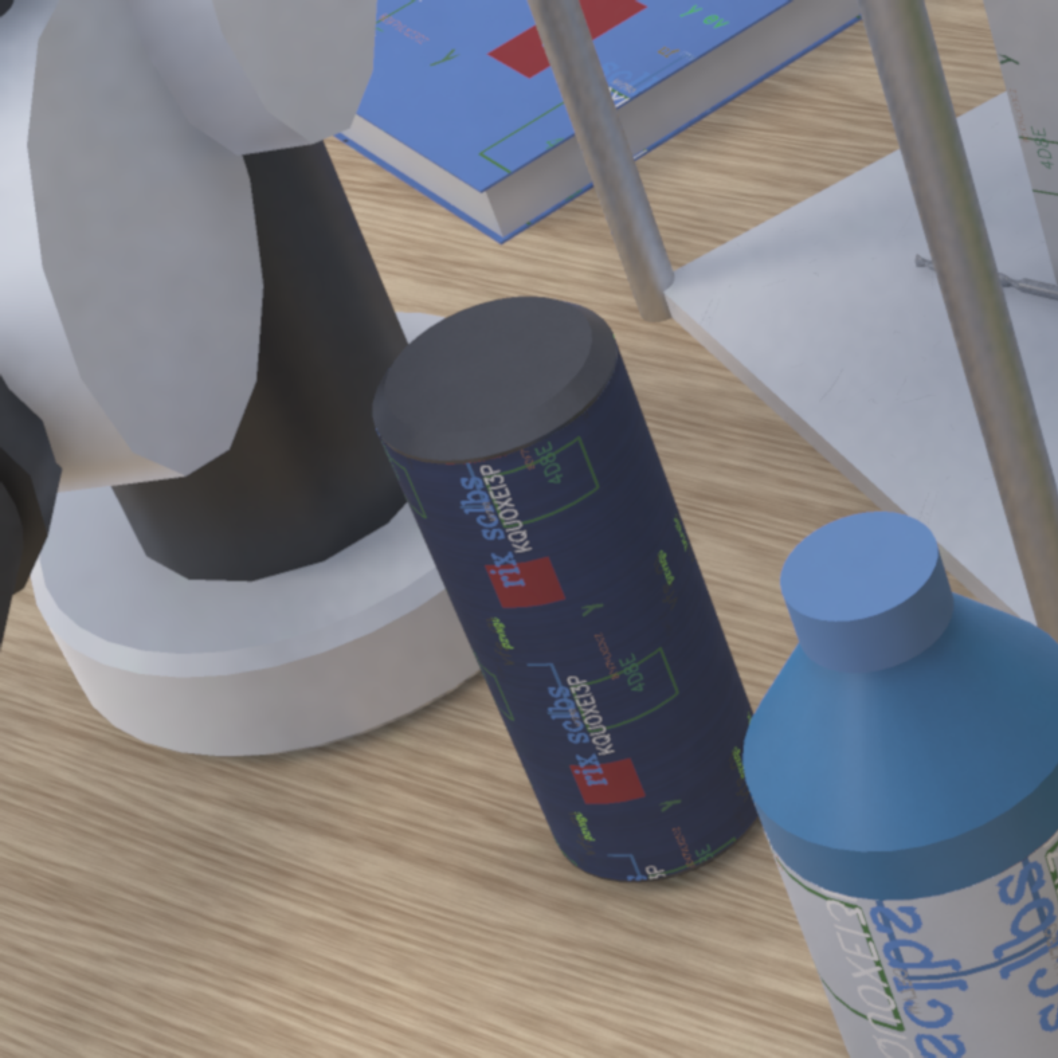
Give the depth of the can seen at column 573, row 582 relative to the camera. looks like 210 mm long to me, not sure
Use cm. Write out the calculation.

Actual size ≈ 13.9 cm
Opposite edges: (467, 307), (677, 876)
Apparent size = √((677 - 467)² + (876 - 307)²) = 607 px
Focal length ≈ 3350 px
Distance = focal length · actual size / apparent size = 3350 · 13.9 / 607 = 76.7 cm
